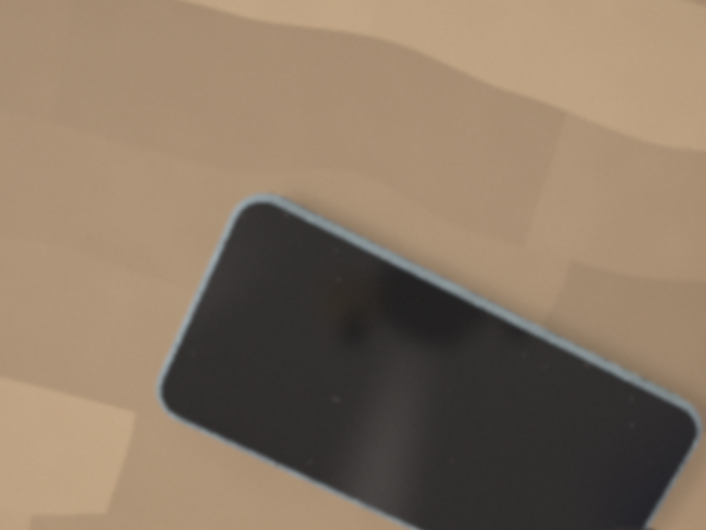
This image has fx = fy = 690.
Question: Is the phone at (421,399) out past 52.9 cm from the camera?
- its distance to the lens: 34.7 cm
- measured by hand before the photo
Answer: No

